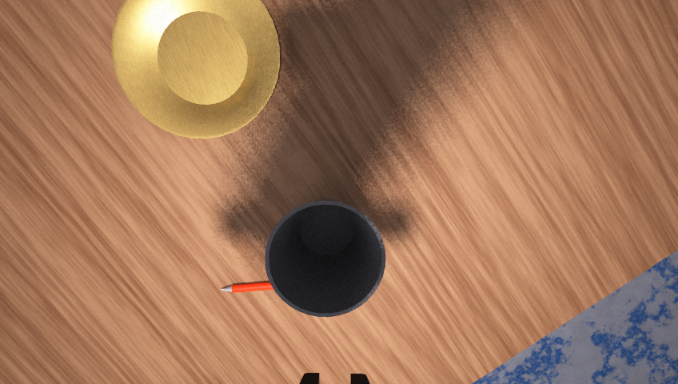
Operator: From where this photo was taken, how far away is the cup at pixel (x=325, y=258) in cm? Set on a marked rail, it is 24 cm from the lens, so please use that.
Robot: 24
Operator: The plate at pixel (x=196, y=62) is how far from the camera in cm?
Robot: 22.5
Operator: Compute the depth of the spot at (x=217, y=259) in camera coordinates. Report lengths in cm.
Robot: 24.8
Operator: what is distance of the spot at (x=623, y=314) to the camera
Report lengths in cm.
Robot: 85.6
